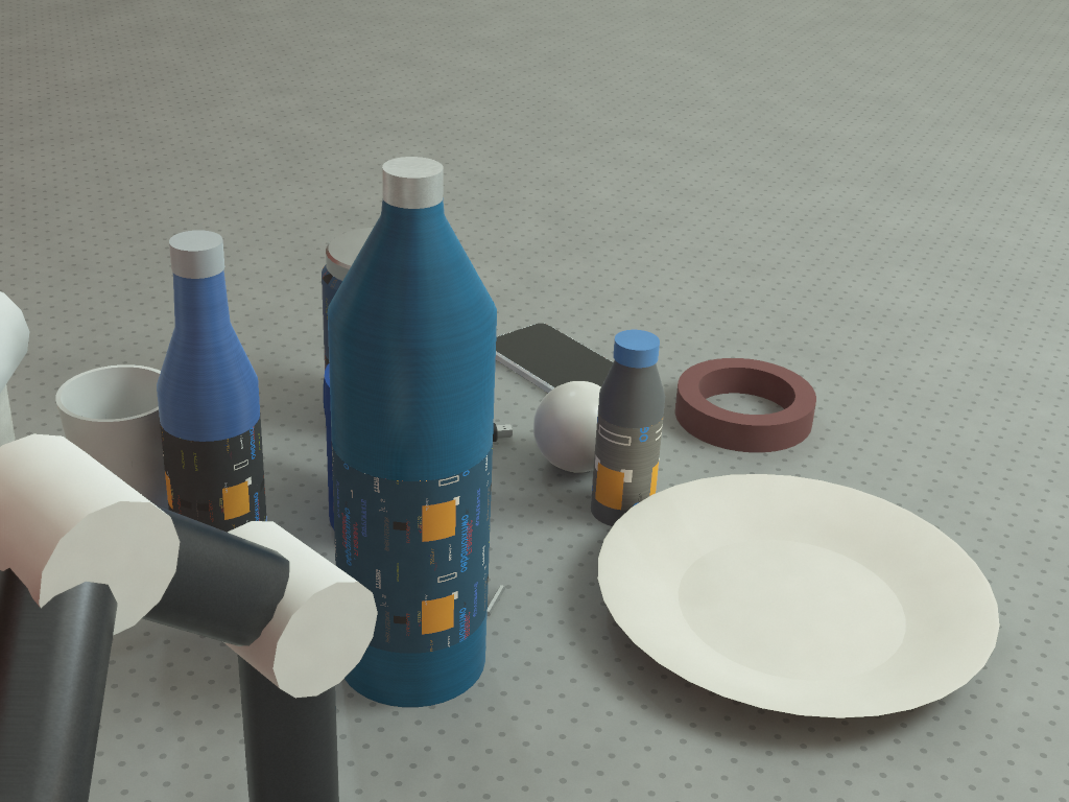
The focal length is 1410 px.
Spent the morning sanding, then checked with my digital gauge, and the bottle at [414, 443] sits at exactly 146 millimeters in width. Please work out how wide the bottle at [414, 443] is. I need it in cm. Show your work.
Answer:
True span ≈ 14.6 cm (your figure)
Answer: 14.6 cm
